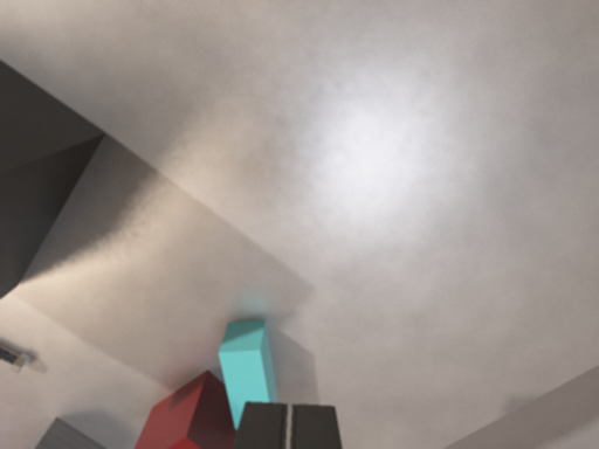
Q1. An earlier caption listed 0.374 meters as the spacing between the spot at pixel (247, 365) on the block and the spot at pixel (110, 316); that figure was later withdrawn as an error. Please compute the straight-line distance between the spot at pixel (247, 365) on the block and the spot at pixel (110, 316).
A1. About 0.086 meters.

